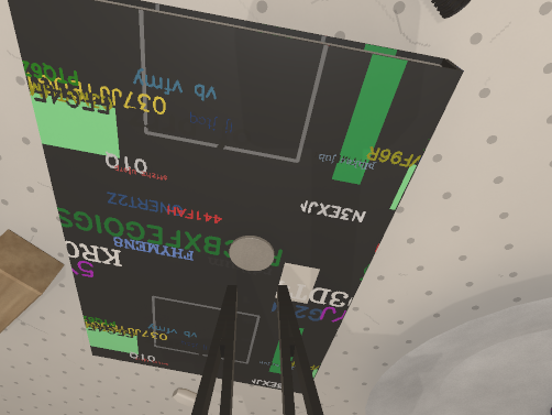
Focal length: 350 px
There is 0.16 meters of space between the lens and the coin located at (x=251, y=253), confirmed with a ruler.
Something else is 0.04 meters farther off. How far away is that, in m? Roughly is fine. It works out to 0.2 meters.
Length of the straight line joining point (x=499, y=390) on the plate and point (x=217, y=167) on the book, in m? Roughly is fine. The direct distance between point (x=499, y=390) on the plate and point (x=217, y=167) on the book works out to 0.24 meters.
